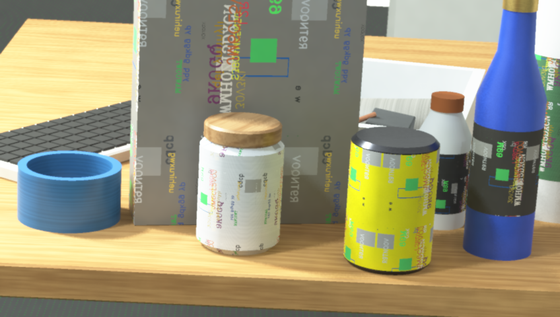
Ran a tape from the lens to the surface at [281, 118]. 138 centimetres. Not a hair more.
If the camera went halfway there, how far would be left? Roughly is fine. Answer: 69 centimetres
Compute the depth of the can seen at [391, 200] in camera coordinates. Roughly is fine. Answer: 127 centimetres
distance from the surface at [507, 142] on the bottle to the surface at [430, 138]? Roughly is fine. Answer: 7 centimetres
